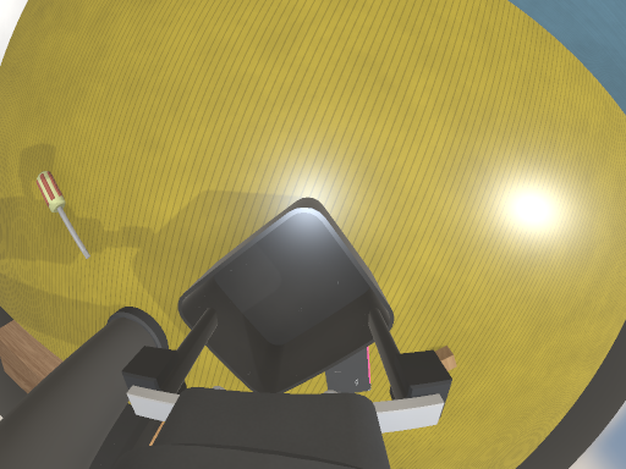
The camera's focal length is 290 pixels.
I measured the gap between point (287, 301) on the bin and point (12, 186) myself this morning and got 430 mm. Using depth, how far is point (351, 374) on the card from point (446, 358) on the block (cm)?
approx. 10.6 centimeters
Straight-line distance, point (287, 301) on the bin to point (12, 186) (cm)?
43 centimeters
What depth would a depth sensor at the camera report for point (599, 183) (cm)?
approx. 24.1 centimeters
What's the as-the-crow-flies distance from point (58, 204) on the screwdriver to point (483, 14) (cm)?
approx. 51.7 centimeters
